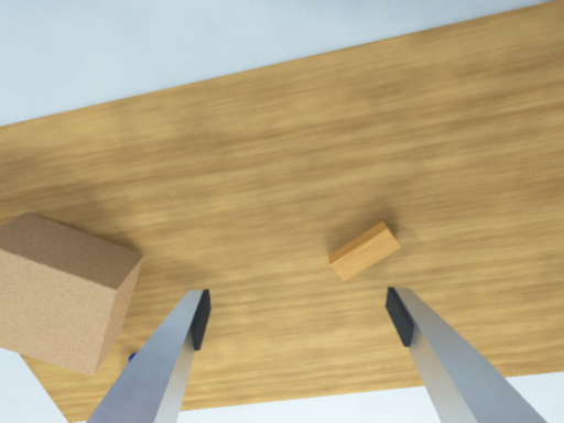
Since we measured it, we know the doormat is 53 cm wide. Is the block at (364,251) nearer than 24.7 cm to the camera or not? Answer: Nope
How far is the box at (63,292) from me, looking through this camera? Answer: Approximately 27.9 cm
